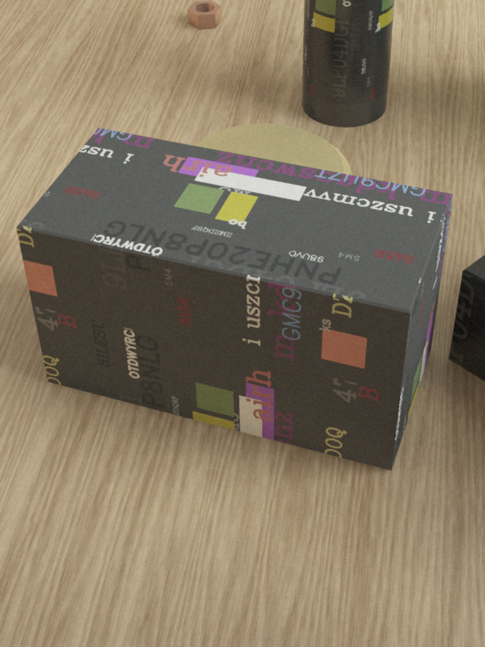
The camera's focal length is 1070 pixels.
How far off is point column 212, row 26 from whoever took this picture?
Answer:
0.68 m.
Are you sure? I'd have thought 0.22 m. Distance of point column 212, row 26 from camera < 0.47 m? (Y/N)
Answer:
N.
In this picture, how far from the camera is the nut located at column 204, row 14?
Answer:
0.67 m.
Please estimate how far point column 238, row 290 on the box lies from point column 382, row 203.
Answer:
0.07 m.
